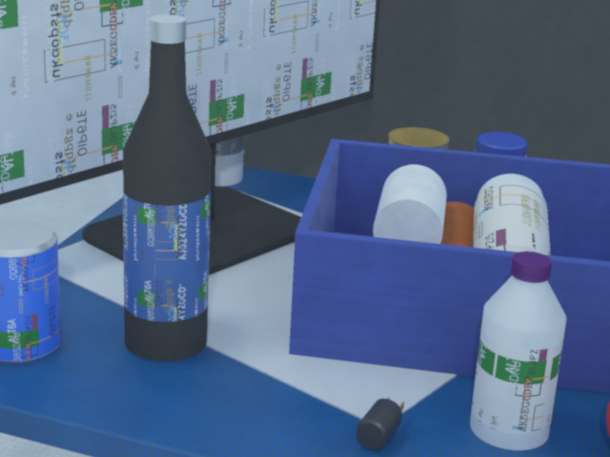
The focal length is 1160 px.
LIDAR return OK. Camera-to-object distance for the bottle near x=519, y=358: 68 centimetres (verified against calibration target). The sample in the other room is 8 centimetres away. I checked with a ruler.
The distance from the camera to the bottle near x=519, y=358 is 68 centimetres.
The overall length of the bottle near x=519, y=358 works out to 12 centimetres.
